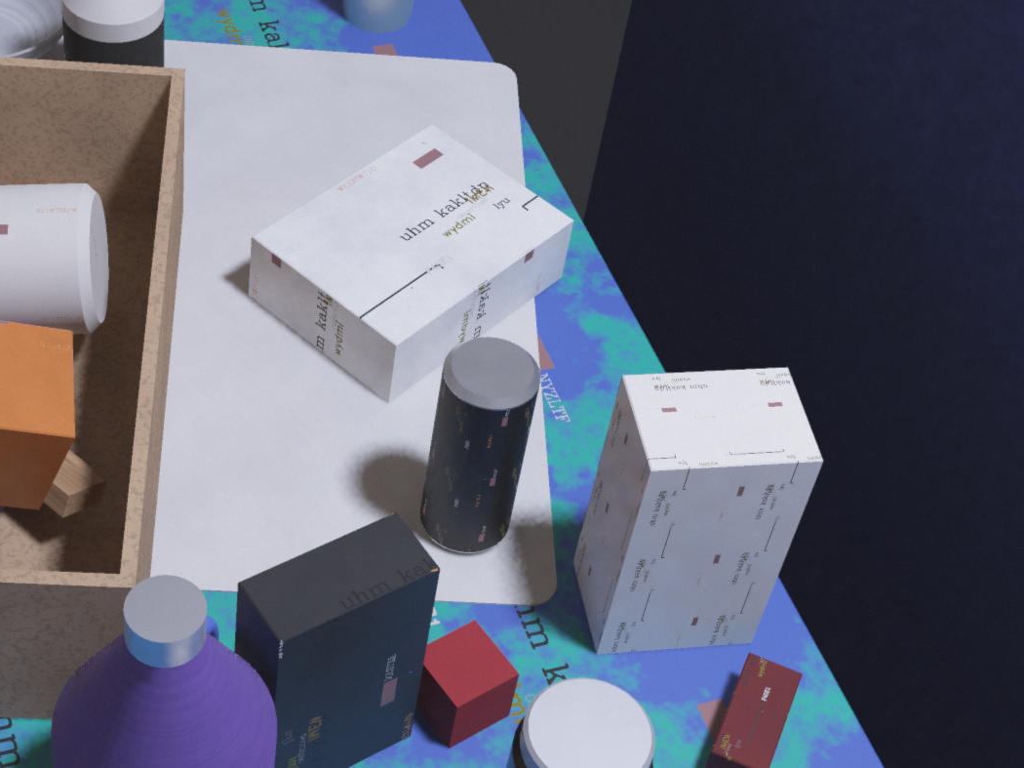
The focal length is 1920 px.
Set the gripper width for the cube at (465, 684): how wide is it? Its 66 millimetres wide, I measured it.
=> 66 millimetres.
